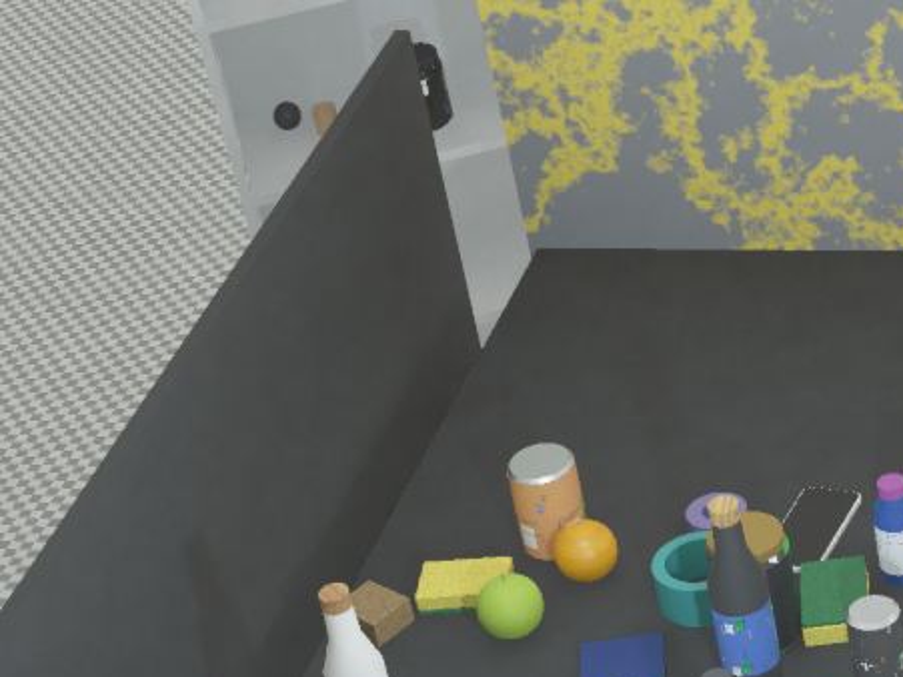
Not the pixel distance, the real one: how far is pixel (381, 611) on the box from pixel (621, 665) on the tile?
around 28 cm
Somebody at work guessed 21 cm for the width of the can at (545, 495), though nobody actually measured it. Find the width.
around 7 cm
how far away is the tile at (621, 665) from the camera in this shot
around 330 cm
